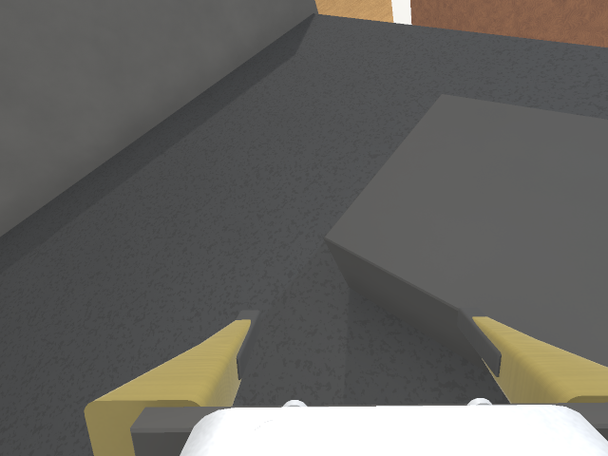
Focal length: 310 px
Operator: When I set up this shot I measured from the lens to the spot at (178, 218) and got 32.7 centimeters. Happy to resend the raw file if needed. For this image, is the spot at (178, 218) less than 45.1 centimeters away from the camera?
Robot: Yes.
